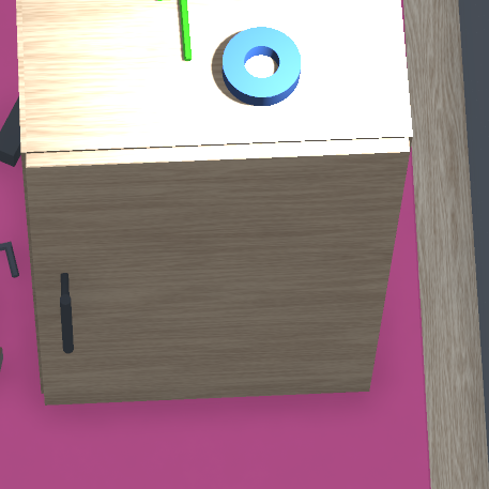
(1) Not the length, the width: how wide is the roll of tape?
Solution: 0.2 ft
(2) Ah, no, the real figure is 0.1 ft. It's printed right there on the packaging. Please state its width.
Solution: 0.1 ft
